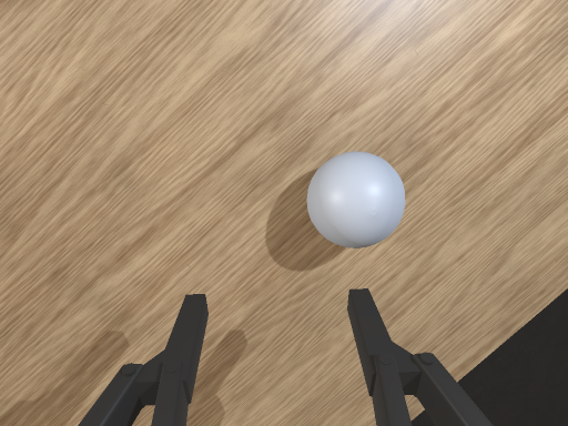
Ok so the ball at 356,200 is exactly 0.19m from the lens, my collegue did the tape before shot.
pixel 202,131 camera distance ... 0.222m
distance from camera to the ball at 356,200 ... 0.19m
